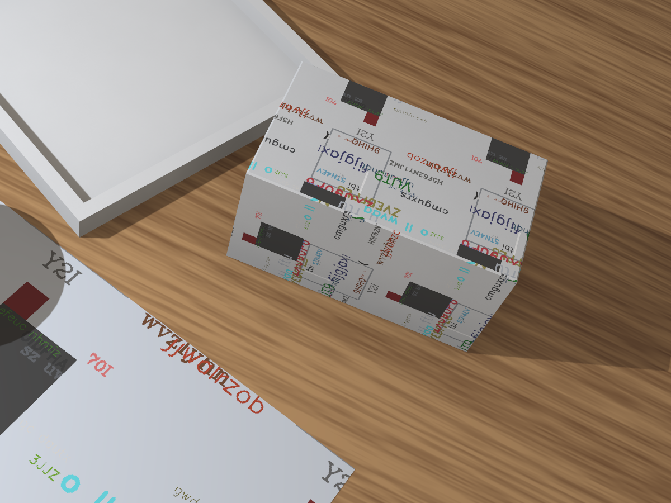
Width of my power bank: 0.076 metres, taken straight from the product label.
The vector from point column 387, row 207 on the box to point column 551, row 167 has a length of 0.165 metres.
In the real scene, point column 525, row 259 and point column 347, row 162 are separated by 0.132 metres, point to point.
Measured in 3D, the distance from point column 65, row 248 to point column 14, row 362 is 0.062 metres.
